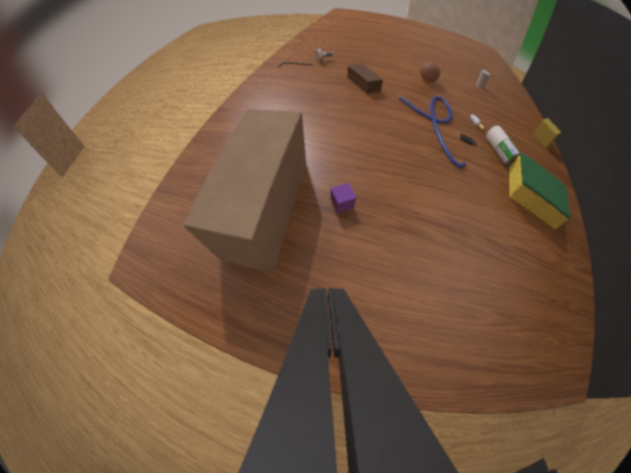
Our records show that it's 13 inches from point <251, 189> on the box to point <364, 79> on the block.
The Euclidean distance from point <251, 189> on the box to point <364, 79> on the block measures 13 inches.
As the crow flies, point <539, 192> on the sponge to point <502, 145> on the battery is 4.1 inches.
